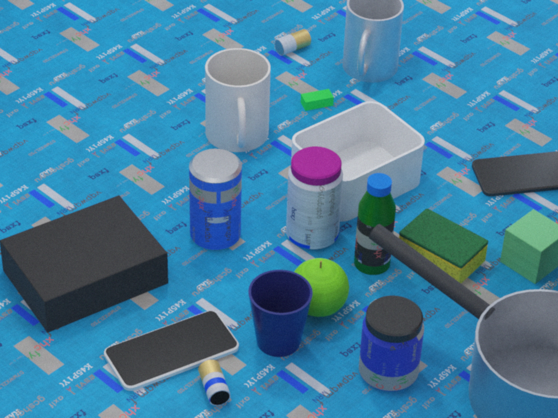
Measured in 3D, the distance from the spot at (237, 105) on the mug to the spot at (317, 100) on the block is 0.17 m.
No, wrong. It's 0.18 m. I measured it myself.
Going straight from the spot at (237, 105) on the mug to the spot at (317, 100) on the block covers 0.18 m.
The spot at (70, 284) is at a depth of 2.02 m.
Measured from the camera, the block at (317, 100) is 2.4 m away.
